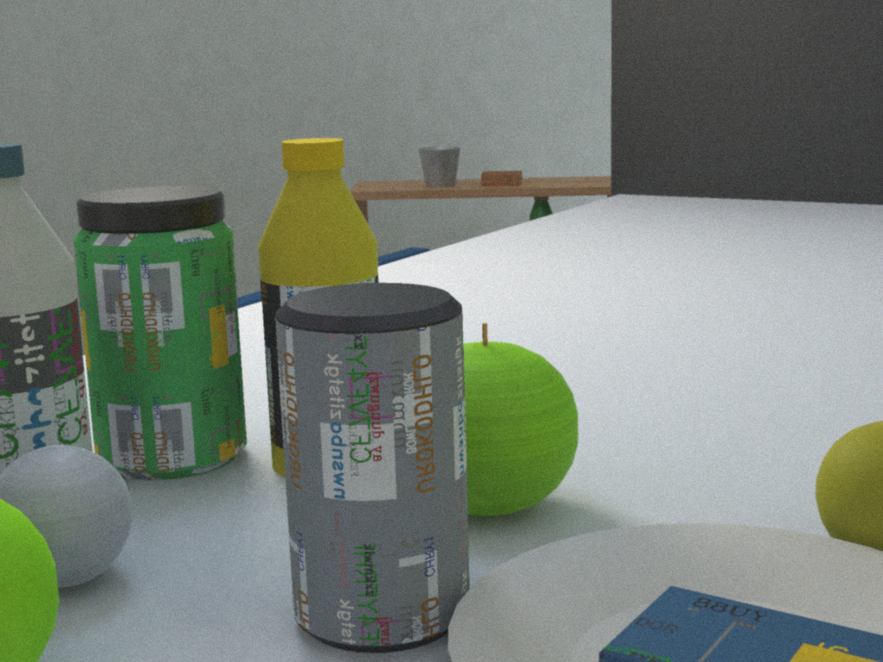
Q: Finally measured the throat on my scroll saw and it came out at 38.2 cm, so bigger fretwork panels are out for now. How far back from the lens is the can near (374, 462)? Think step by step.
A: Actual span ≈ 13.2 cm
Edges: (367, 282), (389, 651)
Apparent span = √((389 − 367)² + (651 − 282)²) = 370 px
Focal length ≈ 1220 px
Distance from the camera = focal length × actual span / apparent span = 1220 × 13.2 / 370 = 43.5 cm
